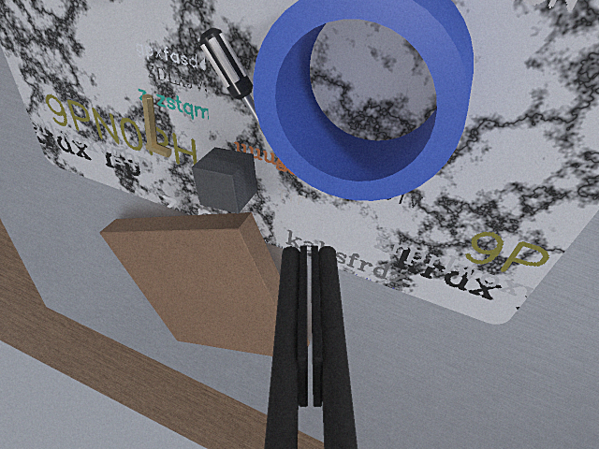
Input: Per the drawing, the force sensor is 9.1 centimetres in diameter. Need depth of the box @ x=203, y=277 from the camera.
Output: 35.4 centimetres
